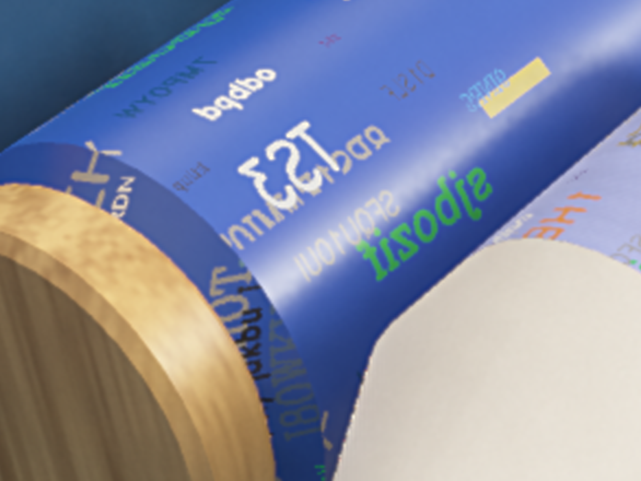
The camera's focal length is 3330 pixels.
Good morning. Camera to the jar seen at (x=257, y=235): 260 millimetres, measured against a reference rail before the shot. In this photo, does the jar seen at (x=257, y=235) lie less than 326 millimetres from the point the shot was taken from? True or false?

True

